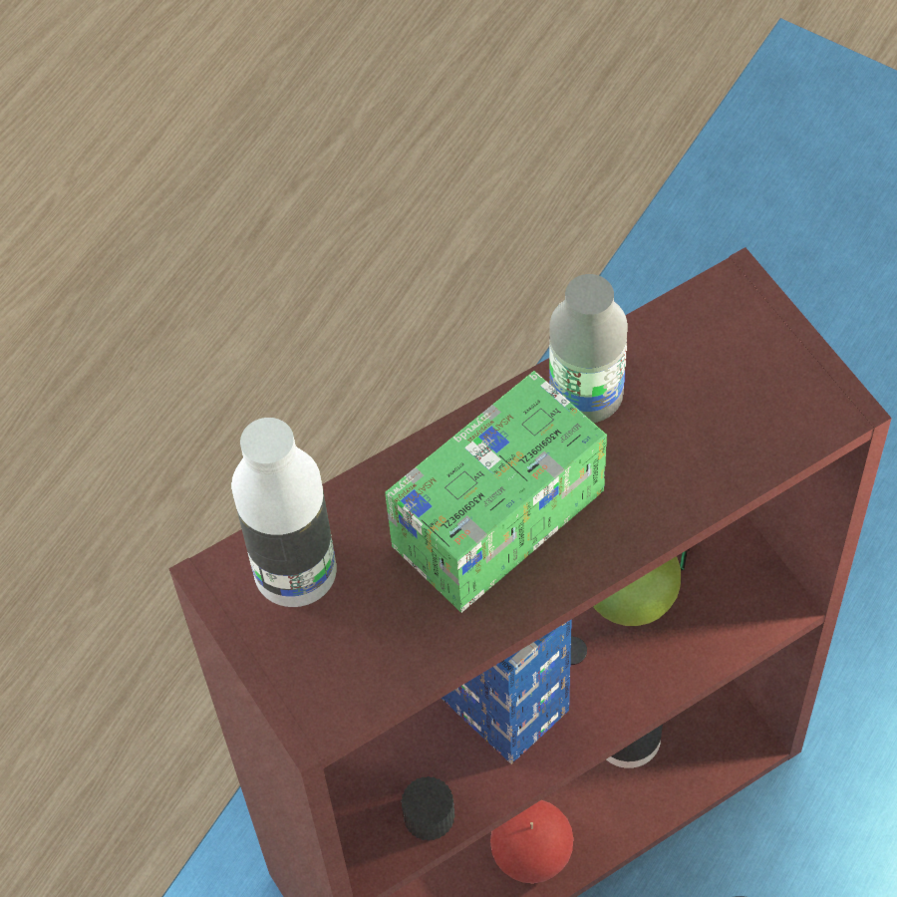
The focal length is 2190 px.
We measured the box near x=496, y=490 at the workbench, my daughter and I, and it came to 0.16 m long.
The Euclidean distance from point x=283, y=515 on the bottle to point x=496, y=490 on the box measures 0.15 m.
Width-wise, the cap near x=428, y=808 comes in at 0.04 m.
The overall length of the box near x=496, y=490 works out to 0.16 m.
